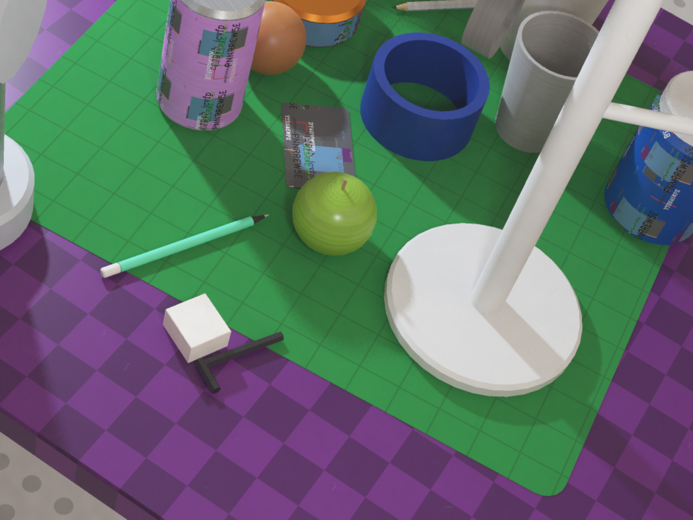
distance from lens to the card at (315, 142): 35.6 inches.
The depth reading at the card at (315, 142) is 35.6 inches.
